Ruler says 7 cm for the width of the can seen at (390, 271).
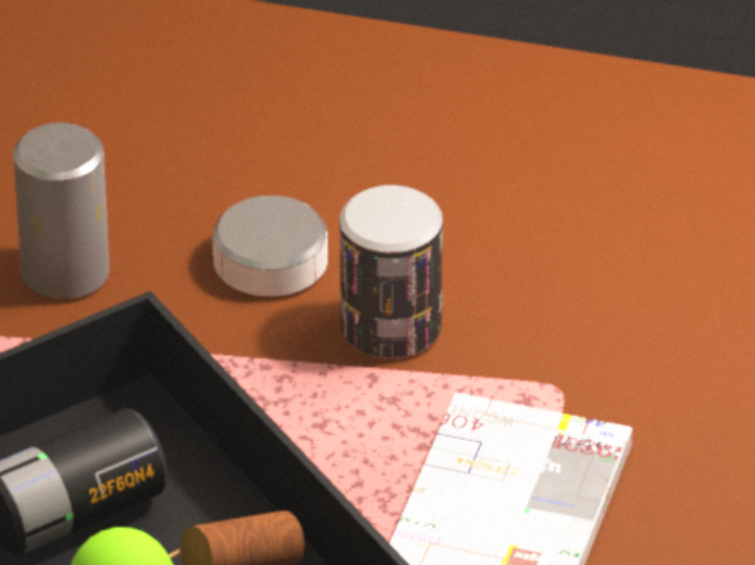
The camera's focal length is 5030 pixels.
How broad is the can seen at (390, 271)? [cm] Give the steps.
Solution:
Real size = 7.0 cm, as given
Answer: 7.0 cm
